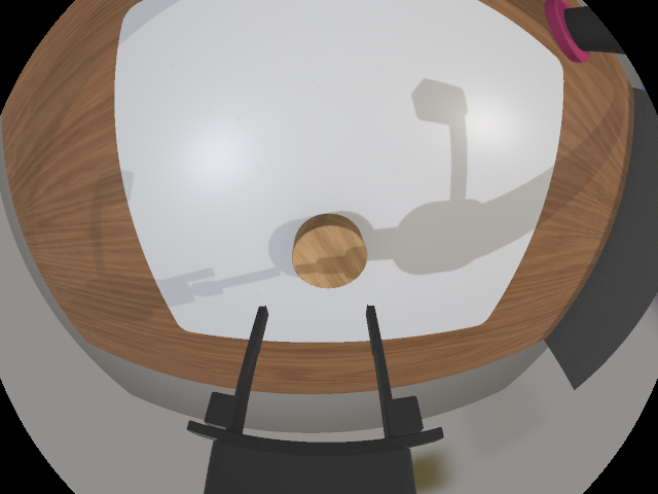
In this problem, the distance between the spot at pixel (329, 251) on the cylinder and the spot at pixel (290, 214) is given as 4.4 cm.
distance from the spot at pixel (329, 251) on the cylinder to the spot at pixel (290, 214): 4.4 cm
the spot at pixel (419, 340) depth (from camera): 28.4 cm
